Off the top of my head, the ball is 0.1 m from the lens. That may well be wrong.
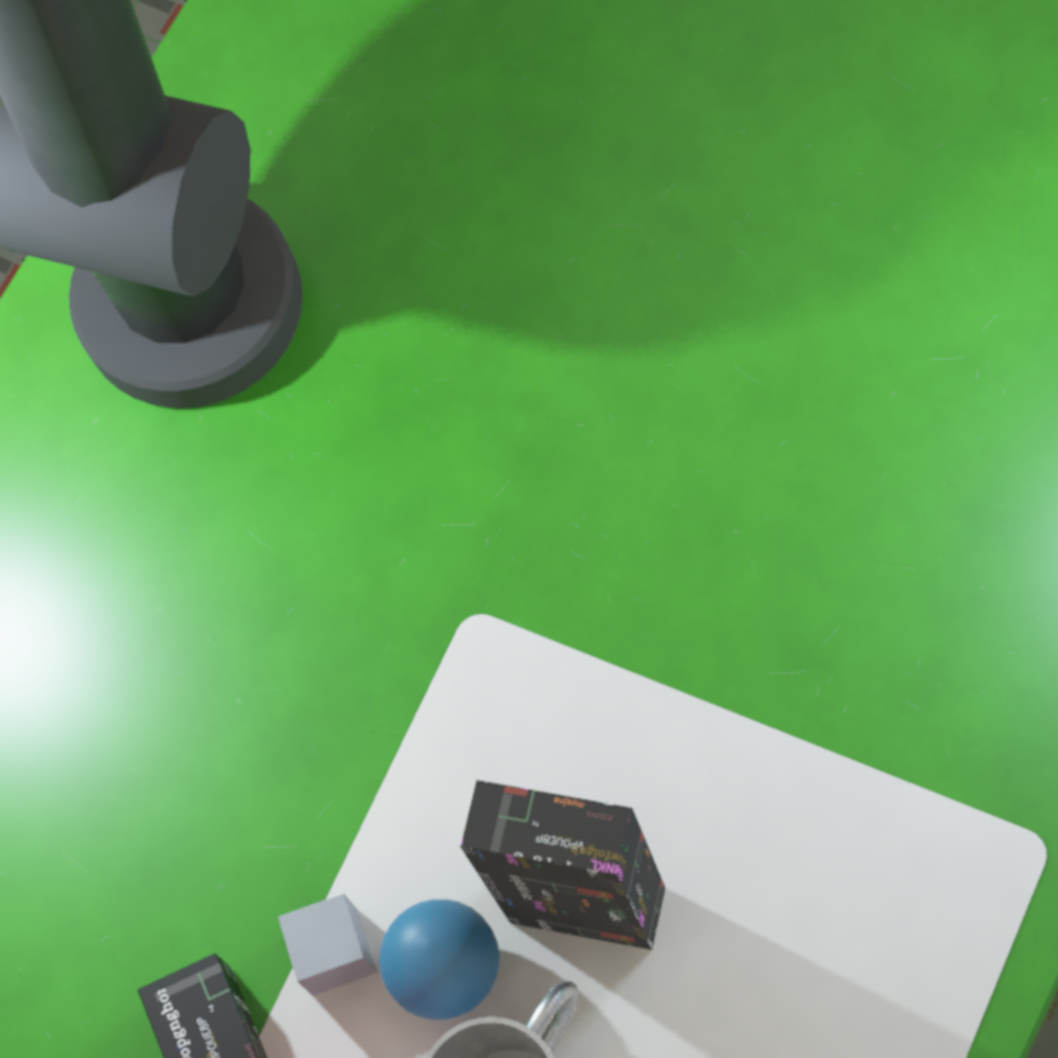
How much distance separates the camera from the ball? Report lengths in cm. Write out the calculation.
Real size ≈ 6.5 cm
Opposite edges: (386, 932), (491, 985)
Apparent size = √((491 - 386)² + (985 - 932)²) = 118 px
Focal length ≈ 2890 px
Distance = focal length × real size / apparent size = 2890 × 6.5 / 118 = 159.2 cm
